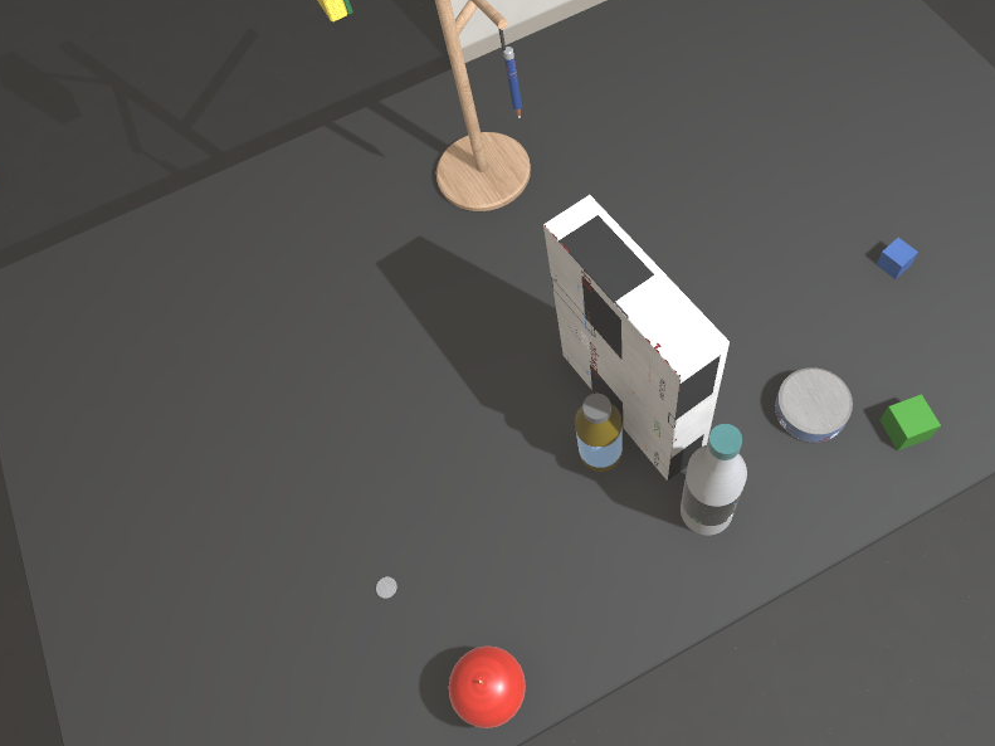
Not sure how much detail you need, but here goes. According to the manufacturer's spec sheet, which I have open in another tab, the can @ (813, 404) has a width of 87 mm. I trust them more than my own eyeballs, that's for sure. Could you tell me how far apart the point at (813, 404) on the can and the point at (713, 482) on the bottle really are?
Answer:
244 mm
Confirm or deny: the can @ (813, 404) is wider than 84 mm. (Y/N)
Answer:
Y
